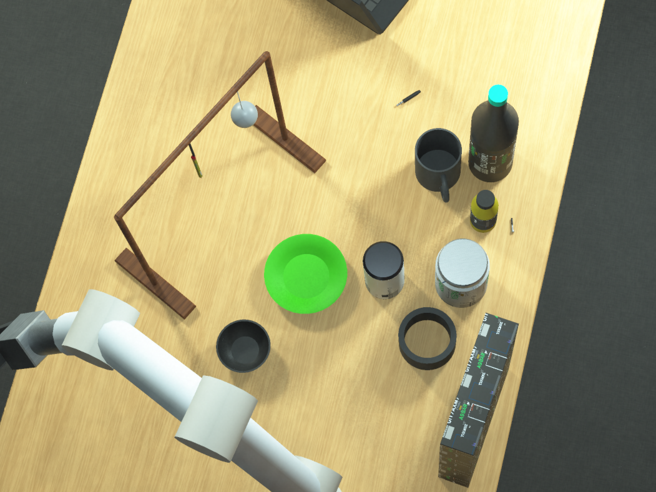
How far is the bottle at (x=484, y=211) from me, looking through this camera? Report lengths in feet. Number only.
8.8
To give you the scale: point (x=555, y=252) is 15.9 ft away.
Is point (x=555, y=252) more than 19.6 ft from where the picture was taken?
no
